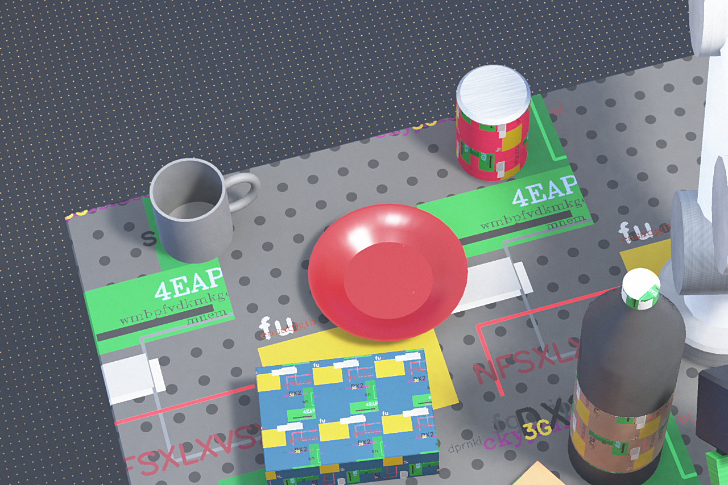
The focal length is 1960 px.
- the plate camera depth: 6.5 ft
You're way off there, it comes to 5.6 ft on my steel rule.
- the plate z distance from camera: 5.6 ft
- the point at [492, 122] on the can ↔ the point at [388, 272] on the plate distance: 0.5 ft
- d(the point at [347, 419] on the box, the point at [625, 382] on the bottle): 0.9 ft
